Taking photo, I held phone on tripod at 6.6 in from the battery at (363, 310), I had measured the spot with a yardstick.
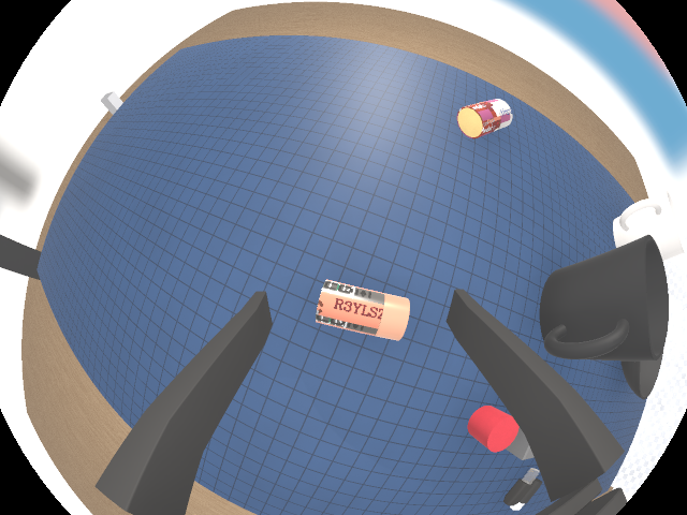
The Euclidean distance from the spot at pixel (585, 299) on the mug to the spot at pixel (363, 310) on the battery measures 8.5 in.
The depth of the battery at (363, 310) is 6.6 in.
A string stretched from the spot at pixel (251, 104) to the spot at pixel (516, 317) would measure 17.3 in.
